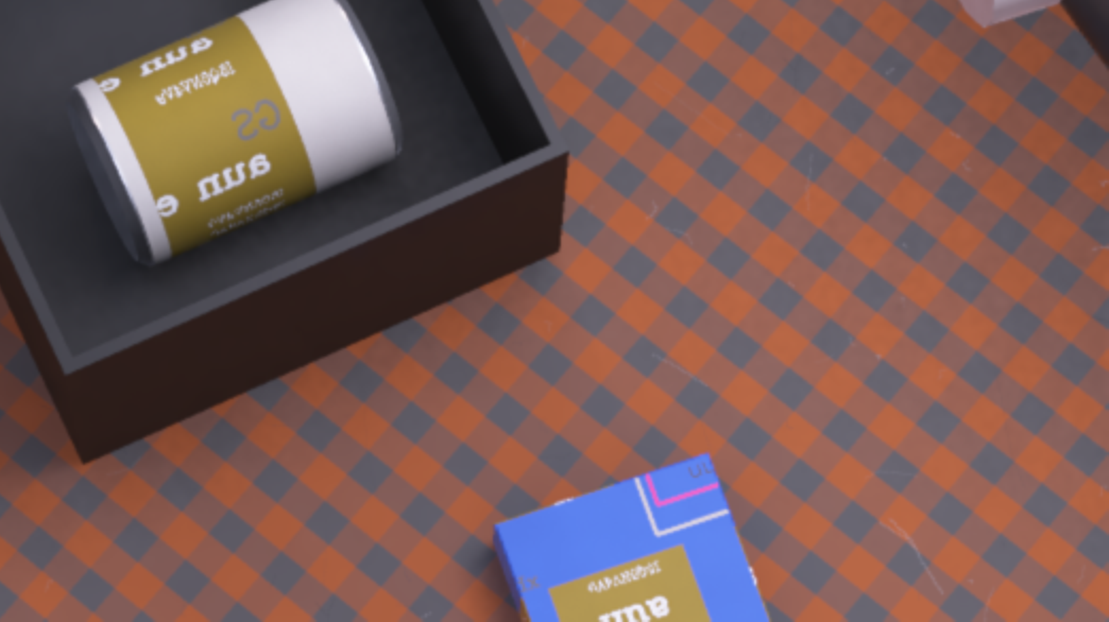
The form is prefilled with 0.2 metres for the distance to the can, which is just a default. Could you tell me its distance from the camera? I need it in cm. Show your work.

Real span ≈ 11.5 cm
Endpoints: (97, 183), (377, 60)
Apparent span = √((377 − 97)² + (183 − 60)²) = 306 px
Focal length ≈ 5620 px
Depth = focal length × real span / apparent span = 5620 × 11.5 / 306 = 211.2 cm
